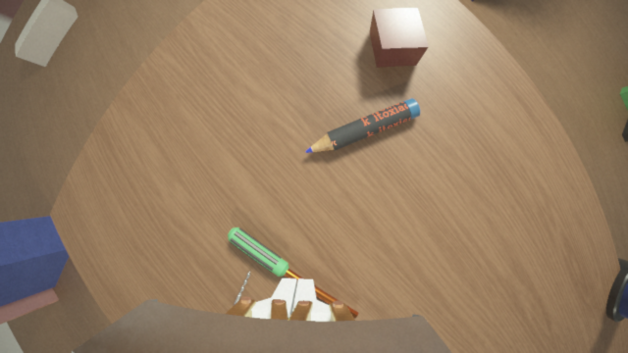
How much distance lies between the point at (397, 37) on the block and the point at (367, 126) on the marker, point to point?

0.074 m or so.

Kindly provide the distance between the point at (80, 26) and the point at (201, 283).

Roughly 2.272 m in a straight line.

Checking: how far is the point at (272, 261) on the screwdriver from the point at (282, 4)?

approx 0.239 m

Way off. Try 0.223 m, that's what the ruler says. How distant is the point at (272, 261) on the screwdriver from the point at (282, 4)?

It comes to 0.223 m.

